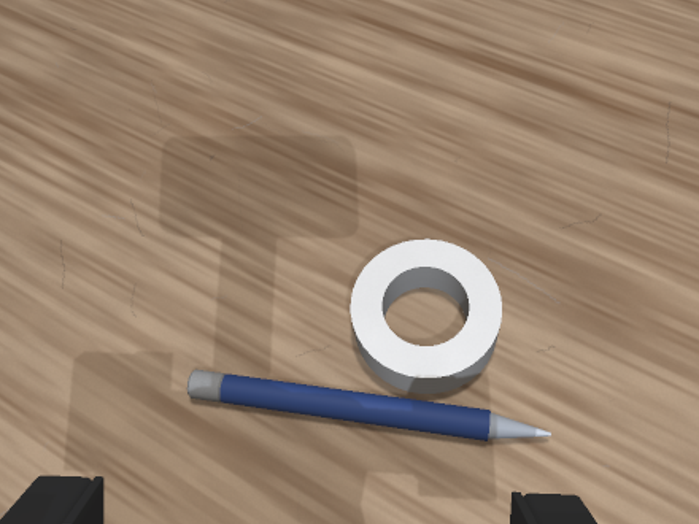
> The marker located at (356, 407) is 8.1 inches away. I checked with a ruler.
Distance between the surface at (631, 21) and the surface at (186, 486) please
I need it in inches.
Approx. 8.4 inches.
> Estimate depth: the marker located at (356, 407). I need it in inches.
8.1 inches.
